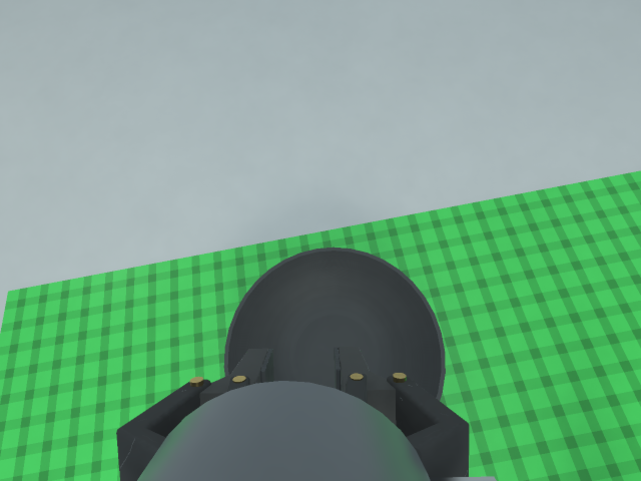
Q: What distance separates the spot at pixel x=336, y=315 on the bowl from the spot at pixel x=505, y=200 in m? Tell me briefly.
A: My estimate is 0.199m.
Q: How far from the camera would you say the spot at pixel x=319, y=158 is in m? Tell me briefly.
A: Close to 0.377m.
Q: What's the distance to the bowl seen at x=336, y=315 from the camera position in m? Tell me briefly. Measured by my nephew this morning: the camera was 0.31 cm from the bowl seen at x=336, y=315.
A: About 0.307m, going by the photo. Is 0.31 cm a typo?
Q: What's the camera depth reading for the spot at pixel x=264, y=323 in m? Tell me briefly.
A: 0.294m or so.
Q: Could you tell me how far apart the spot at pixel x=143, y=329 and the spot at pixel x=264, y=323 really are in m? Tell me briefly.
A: Straight line: 0.117m.
